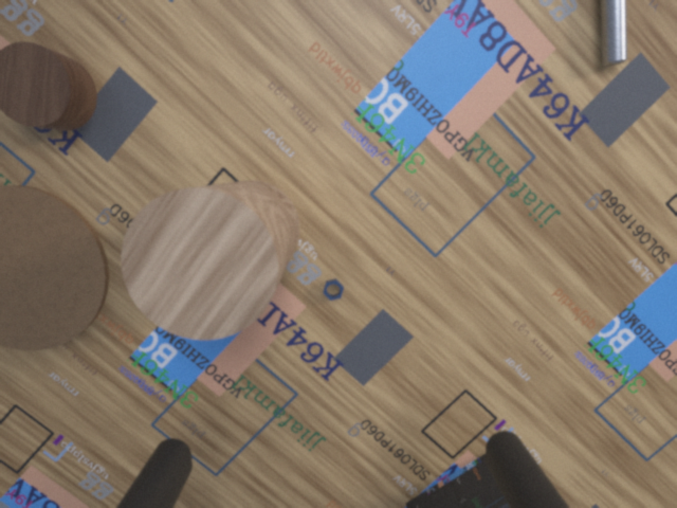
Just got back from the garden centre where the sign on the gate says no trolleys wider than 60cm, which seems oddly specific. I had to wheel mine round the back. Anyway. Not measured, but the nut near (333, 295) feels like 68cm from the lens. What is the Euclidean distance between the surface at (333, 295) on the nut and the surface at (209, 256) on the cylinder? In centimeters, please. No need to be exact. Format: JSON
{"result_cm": 10}
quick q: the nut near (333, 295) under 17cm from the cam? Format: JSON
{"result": false}
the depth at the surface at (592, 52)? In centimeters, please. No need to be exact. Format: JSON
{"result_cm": 20}
